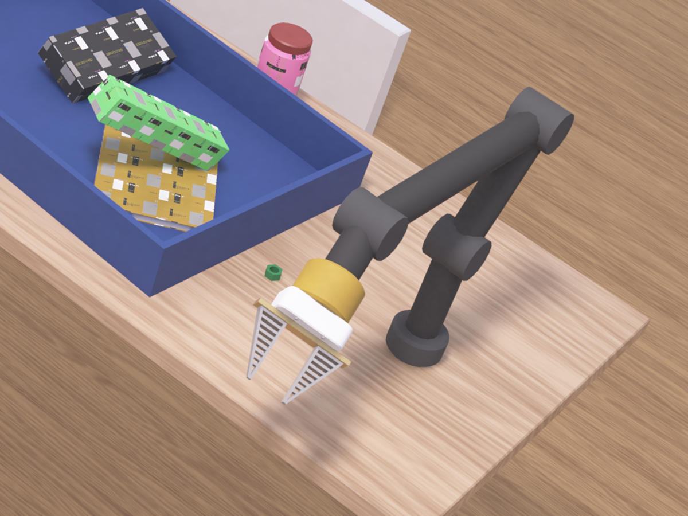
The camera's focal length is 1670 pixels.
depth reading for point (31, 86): 7 feet
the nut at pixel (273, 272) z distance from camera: 7 feet
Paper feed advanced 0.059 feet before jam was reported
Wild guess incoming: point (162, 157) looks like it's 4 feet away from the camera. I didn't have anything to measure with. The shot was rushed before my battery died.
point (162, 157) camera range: 7 feet
